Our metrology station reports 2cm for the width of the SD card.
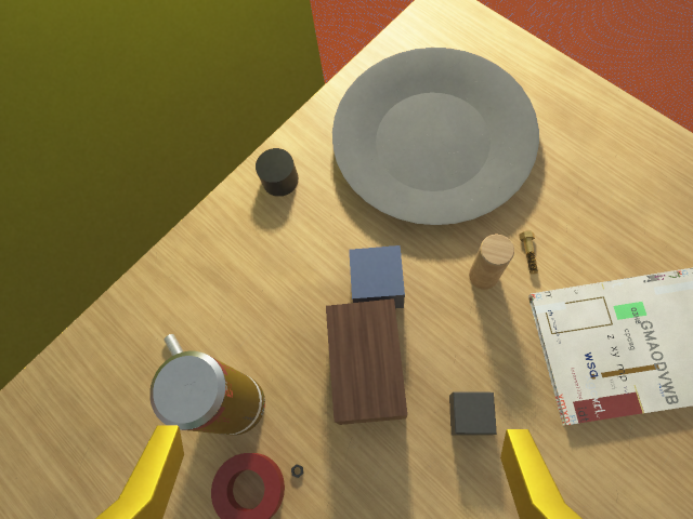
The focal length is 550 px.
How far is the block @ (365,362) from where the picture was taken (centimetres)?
around 44.9 cm
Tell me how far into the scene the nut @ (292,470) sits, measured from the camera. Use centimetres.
around 47 cm
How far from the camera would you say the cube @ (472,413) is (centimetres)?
around 44.7 cm
